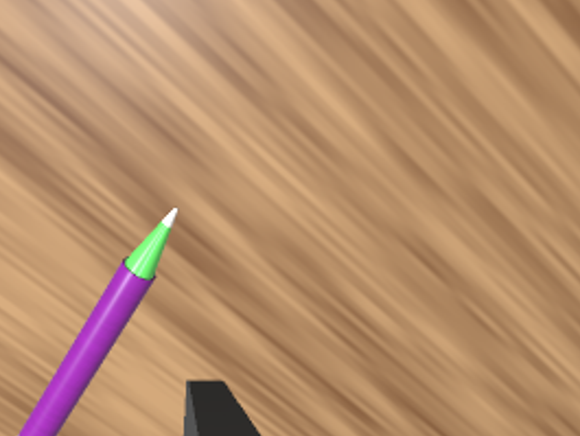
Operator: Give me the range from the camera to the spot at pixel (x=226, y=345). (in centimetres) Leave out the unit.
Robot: 20
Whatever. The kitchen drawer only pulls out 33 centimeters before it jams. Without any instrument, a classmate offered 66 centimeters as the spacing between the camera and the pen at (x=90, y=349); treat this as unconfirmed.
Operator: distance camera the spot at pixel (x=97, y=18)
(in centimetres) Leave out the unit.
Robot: 15
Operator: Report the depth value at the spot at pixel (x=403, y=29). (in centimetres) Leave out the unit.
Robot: 17
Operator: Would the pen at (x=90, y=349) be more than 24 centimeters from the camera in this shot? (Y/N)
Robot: N
